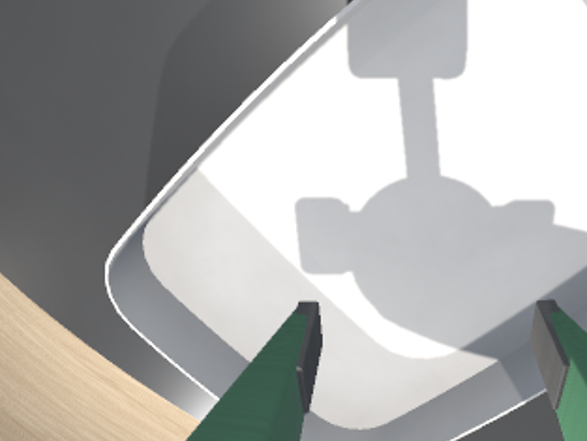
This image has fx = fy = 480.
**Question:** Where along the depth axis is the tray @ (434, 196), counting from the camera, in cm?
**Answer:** 24.1 centimetres

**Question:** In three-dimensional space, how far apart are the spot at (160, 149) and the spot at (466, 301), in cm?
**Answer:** 19.6 centimetres

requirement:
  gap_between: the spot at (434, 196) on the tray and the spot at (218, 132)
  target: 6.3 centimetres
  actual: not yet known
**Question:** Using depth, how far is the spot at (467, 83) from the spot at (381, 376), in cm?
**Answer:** 19.2 centimetres

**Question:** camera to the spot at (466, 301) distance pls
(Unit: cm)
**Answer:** 26.4 centimetres

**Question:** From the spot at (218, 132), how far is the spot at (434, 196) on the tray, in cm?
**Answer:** 11.4 centimetres

